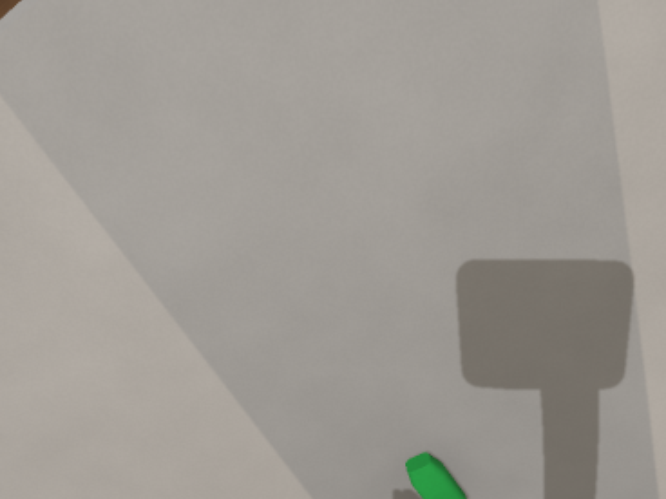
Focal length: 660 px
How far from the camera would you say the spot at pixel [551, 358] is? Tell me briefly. 0.18 meters from the camera.
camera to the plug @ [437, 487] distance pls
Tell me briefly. Estimated at 0.192 meters.
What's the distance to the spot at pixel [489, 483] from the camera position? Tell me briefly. I'd say 0.203 meters.
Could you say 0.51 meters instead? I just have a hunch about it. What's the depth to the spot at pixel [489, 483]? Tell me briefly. That's 0.203 meters.
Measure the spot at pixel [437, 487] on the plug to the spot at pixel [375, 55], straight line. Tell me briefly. Roughly 0.125 meters in a straight line.
